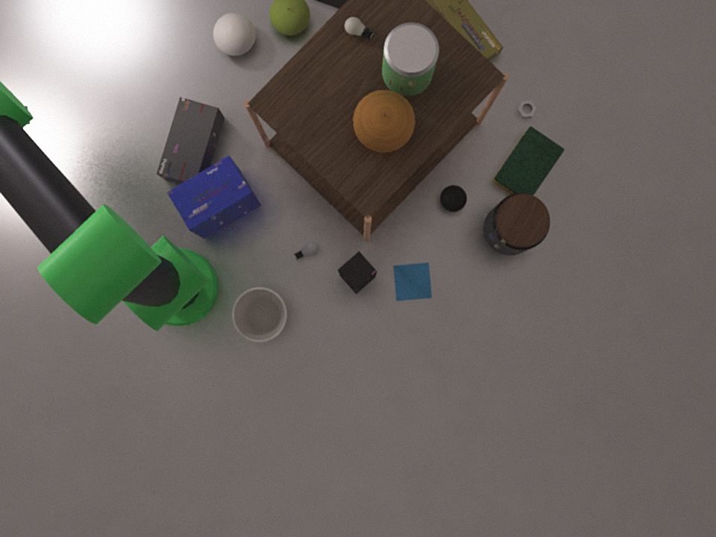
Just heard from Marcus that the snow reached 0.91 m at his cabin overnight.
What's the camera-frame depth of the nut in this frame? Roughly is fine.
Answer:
~1.8 m
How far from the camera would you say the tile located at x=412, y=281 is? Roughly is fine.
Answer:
~1.7 m
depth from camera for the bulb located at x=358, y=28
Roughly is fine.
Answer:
~1.4 m
